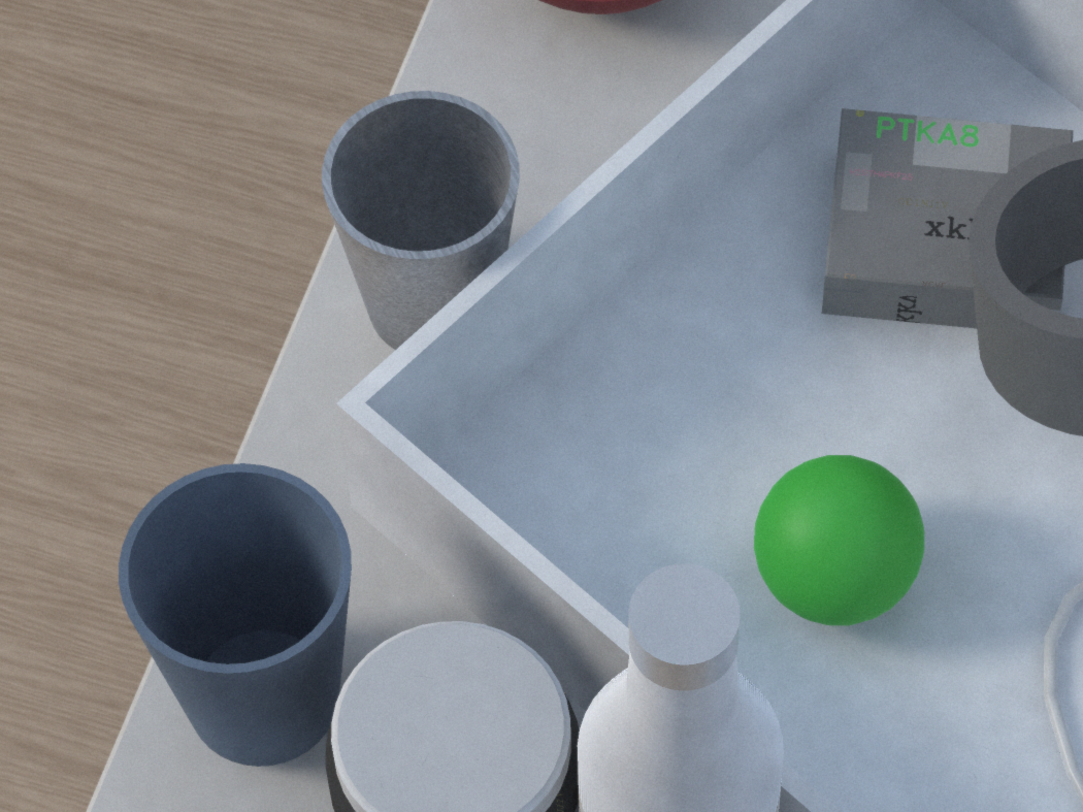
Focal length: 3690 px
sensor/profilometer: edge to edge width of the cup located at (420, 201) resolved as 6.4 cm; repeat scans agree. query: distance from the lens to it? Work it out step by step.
Physical size = 6.4 cm (as stated)
Edges: (342, 241), (518, 175)
Size in pixels = sqrt((518 - 342)^2 + (241 - 175)^2) = 188 px
Depth = focal length * physical size / size in pixels = 3690 * 6.4 / 188 = 125.6 cm
